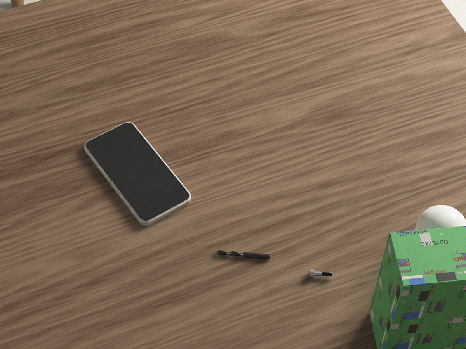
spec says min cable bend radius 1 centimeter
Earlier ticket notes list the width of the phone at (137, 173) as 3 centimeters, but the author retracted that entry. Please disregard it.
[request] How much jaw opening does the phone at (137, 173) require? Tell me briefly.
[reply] 7 centimeters, roughly.
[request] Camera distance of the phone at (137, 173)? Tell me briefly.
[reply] About 119 centimeters from the camera.
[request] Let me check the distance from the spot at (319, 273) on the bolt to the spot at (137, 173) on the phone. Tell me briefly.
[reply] Close to 25 centimeters.
